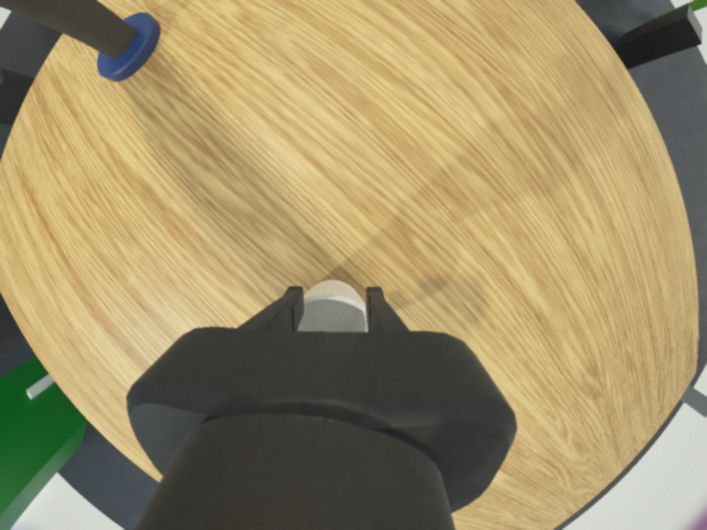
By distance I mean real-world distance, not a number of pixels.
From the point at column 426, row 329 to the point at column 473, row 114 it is 0.21 metres.
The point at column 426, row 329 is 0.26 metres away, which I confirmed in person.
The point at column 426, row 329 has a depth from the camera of 0.26 metres.
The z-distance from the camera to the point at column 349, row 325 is 0.25 metres.
